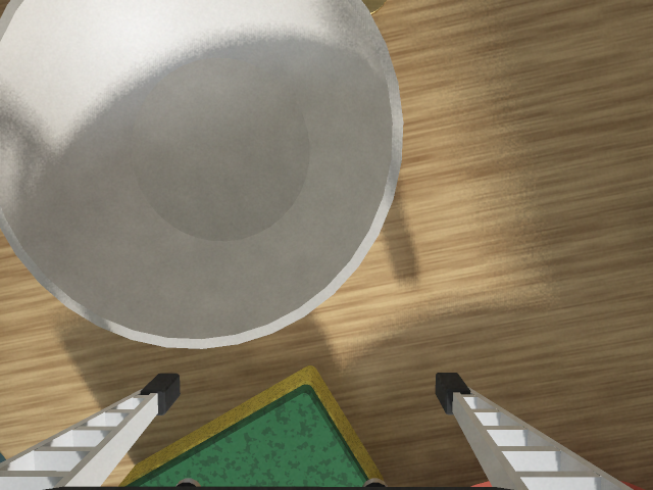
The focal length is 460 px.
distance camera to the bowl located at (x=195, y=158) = 0.17 m.
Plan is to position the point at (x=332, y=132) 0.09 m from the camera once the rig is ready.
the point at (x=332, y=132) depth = 0.16 m.
